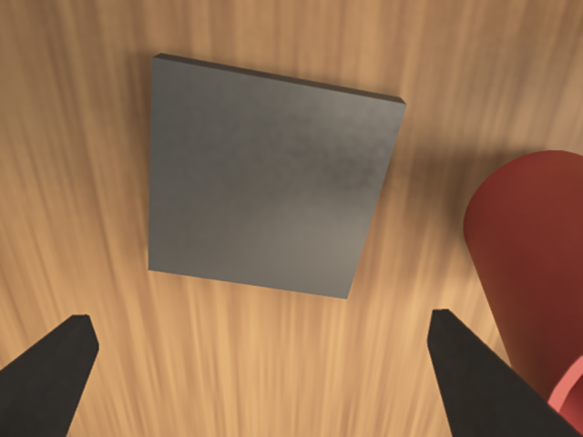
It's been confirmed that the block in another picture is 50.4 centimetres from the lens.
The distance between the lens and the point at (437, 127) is 14 centimetres.
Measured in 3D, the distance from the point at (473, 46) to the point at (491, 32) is 0.6 centimetres.
